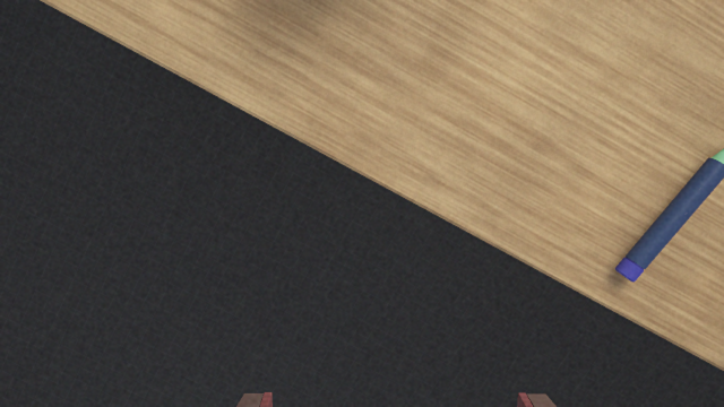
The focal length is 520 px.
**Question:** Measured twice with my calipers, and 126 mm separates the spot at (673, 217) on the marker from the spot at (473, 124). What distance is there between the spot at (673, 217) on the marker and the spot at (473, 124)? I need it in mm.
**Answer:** 126 mm

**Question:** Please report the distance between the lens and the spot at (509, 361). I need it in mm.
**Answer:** ~1272 mm

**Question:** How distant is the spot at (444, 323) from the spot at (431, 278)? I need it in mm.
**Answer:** ~121 mm

